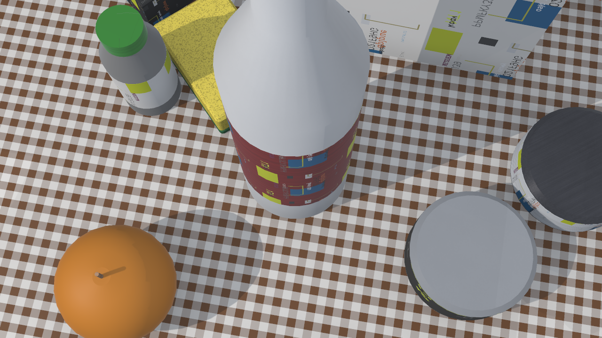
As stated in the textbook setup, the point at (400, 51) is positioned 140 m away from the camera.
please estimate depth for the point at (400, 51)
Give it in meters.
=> 140 m can't be right. It looks like about 0.532 m.
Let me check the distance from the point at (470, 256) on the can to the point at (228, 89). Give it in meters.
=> 0.221 m
